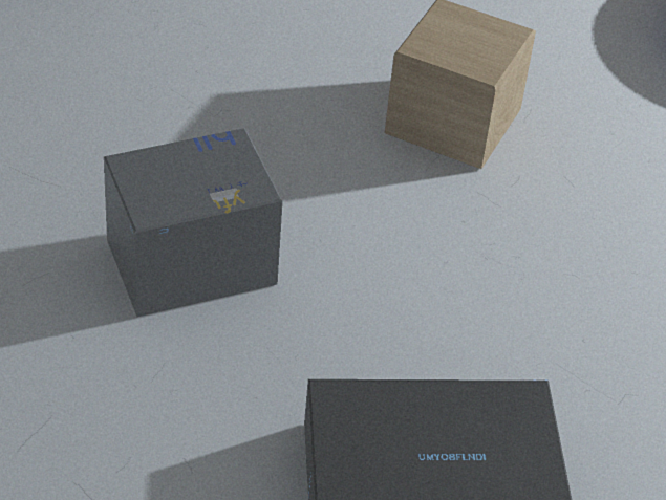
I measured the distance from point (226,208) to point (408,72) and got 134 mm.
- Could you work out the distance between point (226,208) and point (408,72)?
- It's 134 mm, as stated.
